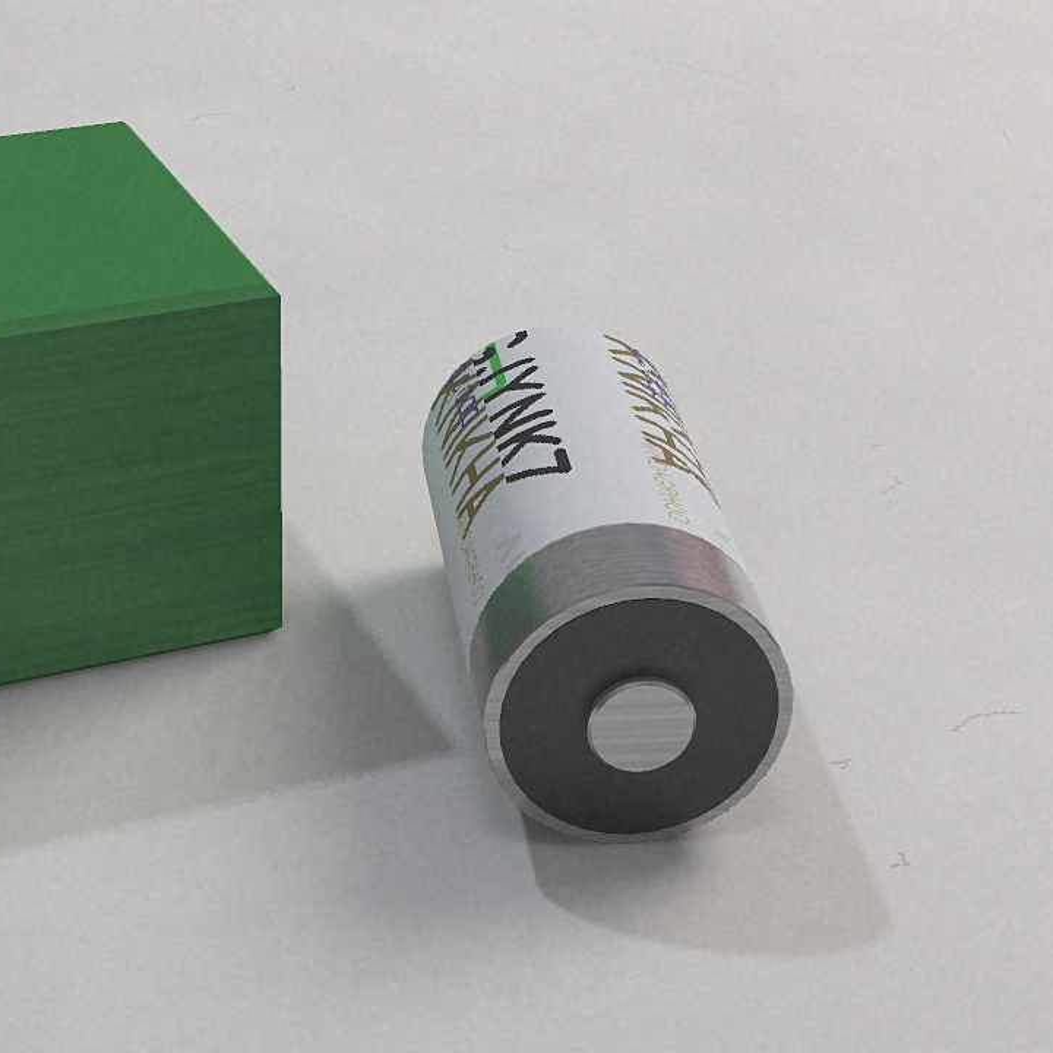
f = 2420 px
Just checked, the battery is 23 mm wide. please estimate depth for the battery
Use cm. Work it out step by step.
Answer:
True size ≈ 2.3 cm (as stated)
Edges: (462, 641), (727, 528)
Apparent size = √((727 - 462)² + (641 - 528)²) = 288 px
Depth = focal length · true size / apparent size = 2420 · 2.3 / 288 = 19.3 cm
